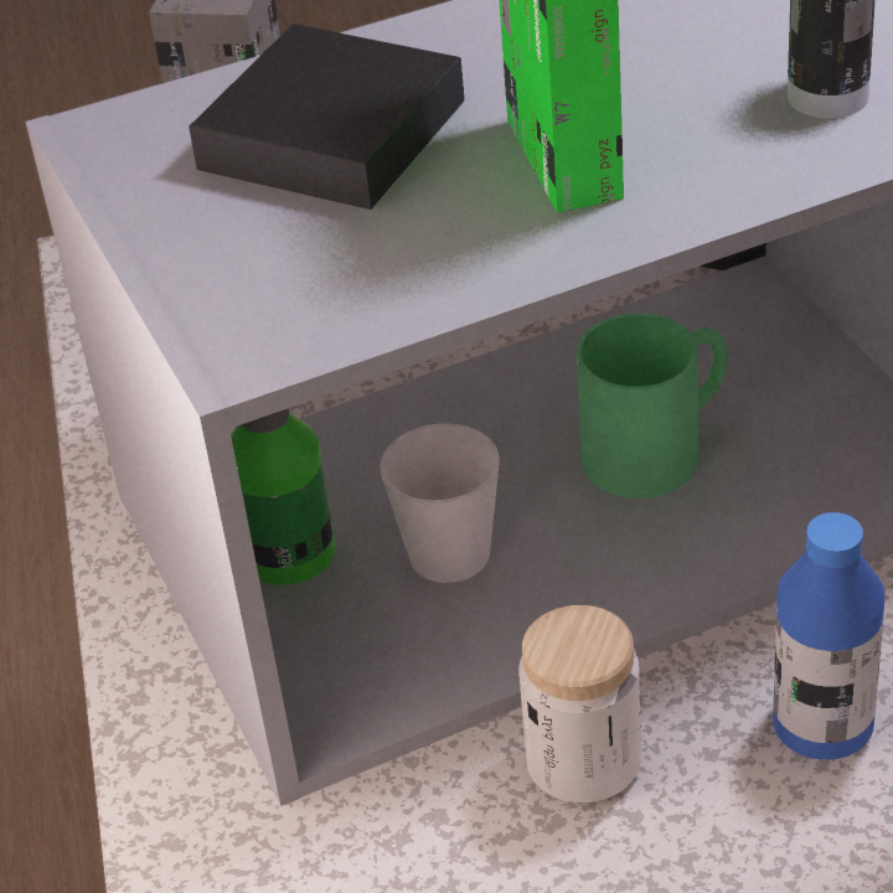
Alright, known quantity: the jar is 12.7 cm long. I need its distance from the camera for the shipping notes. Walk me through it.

True span ~ 12.7 cm, as given
Opposite edges: (574, 605), (588, 802)
Apparent span = sqrt((588 - 574)**2 + (802 - 605)**2) = 197 px
Focal length ~ 2090 px
Distance from the camera = focal length * true span / apparent span = 2090 * 12.7 / 197 = 134.7 cm
